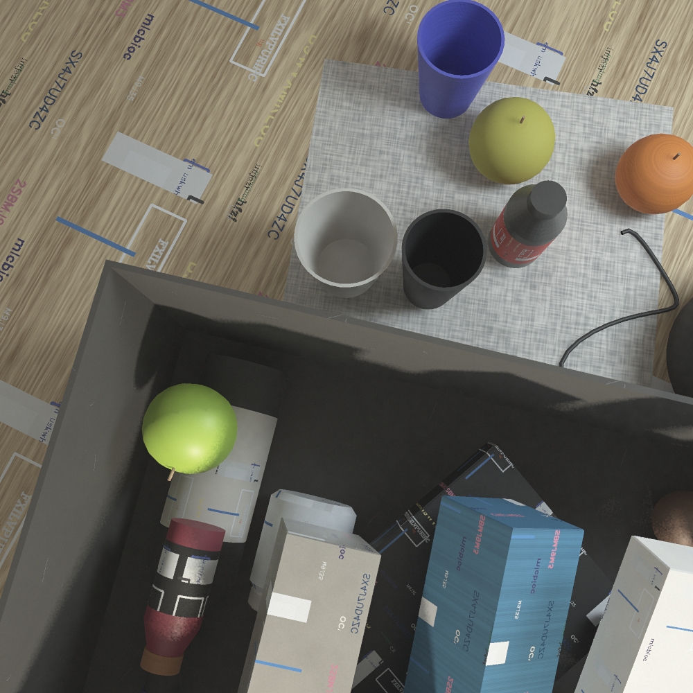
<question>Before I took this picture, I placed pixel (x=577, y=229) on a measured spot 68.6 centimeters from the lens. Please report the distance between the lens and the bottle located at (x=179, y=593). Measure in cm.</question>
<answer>51.2 centimeters.</answer>
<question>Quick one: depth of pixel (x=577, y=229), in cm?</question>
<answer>68.6 centimeters.</answer>
